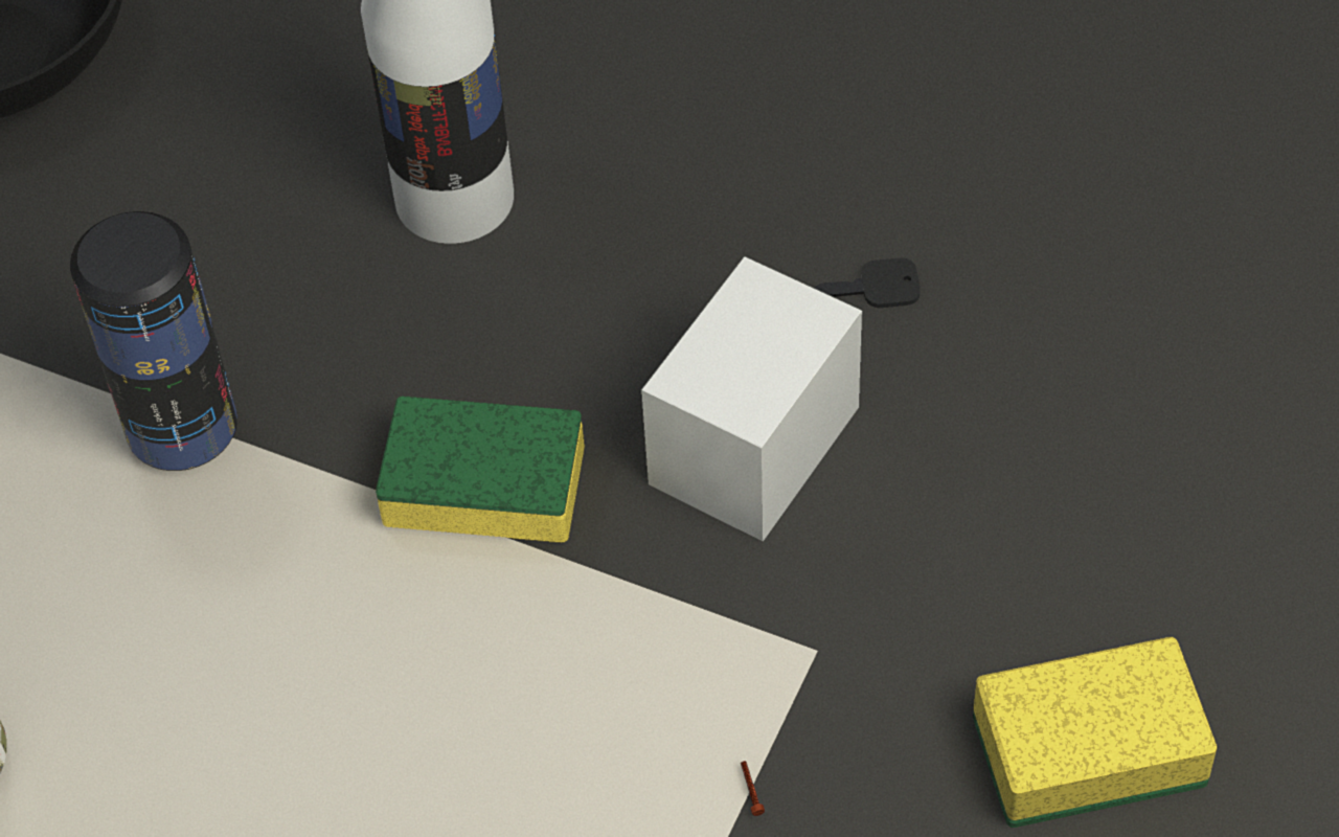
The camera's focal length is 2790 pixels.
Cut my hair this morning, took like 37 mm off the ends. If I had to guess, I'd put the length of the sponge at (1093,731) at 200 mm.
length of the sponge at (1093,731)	94 mm
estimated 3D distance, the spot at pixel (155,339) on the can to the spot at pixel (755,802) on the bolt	332 mm
